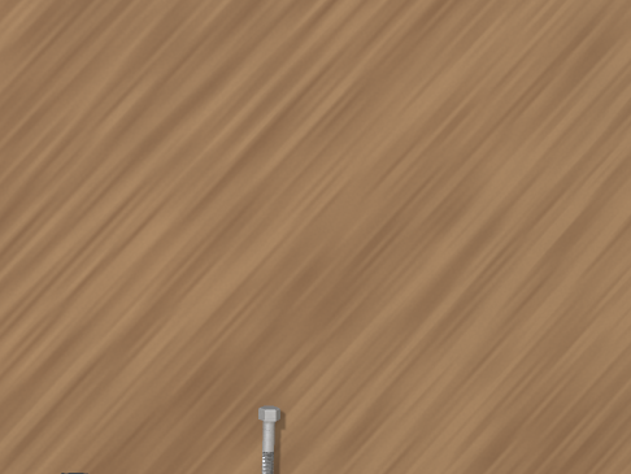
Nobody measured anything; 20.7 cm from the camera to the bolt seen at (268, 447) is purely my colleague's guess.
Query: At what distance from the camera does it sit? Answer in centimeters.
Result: 17.5
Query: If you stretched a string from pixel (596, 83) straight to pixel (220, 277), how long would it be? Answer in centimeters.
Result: 10.7
